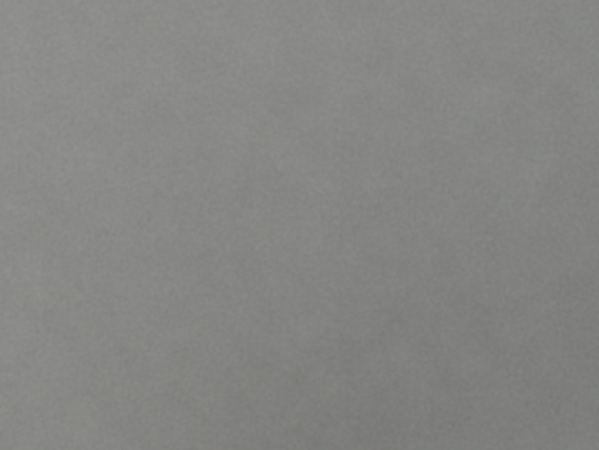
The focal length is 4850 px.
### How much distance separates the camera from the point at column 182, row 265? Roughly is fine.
43 inches

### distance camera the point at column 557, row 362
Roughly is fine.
43 inches

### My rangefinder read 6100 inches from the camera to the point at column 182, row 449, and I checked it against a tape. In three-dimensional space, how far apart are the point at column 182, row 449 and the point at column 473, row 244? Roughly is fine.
4 inches

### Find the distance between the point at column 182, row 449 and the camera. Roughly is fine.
I think there's been a mix-up: it looks like 44 inches, not 6100 inches.

